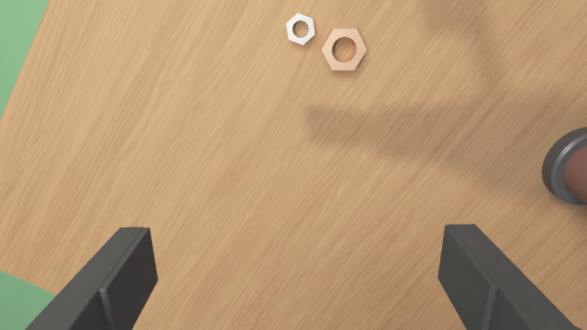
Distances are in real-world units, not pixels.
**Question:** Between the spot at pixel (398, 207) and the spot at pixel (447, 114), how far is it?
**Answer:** 12.2 centimetres.

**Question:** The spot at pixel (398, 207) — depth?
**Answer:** 46.2 centimetres.

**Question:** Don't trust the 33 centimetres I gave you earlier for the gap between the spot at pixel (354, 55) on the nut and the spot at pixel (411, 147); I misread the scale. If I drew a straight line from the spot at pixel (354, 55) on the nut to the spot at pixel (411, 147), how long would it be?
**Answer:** 12.7 centimetres.

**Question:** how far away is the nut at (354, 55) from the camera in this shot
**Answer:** 38 centimetres.

